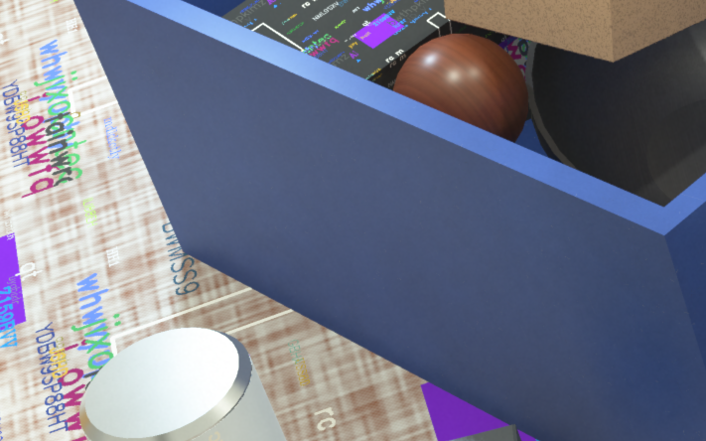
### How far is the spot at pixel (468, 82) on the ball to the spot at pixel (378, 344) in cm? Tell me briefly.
About 13.9 cm.

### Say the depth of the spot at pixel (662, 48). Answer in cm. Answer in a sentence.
That's 140.2 cm.

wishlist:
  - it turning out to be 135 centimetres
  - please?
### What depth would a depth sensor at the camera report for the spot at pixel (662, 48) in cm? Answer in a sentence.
The camera is 140.2 cm from the spot at pixel (662, 48).

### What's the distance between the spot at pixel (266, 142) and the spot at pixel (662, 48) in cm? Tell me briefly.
About 20.6 cm apart.

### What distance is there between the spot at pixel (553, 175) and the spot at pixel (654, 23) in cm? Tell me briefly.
About 14.6 cm, straight-line.

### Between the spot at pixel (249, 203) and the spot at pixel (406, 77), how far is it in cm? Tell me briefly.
Close to 11.3 cm.

